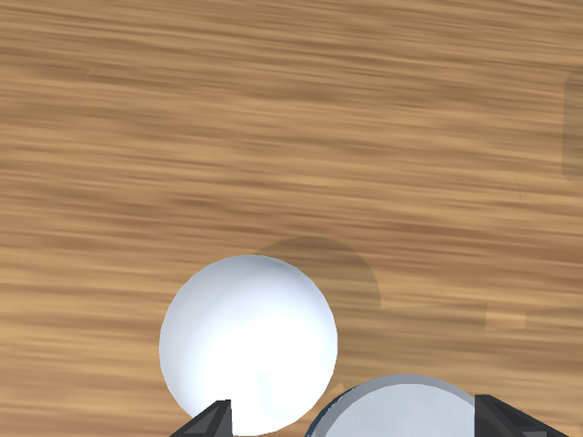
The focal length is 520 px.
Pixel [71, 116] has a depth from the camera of 268 mm.
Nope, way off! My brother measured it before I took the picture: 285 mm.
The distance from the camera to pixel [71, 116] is 285 mm.
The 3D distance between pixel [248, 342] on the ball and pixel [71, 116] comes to 179 mm.
